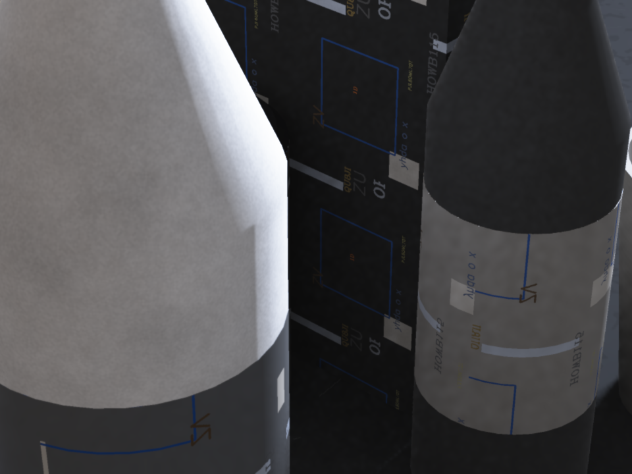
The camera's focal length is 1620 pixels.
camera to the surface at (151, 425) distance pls I'd say 34.8 centimeters.
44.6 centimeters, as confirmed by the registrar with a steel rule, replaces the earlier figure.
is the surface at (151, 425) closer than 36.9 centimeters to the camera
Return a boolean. false
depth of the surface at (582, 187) The depth is 58.8 centimeters.
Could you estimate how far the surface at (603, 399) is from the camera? 74.6 centimeters.
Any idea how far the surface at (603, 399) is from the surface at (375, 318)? It comes to 11.6 centimeters.
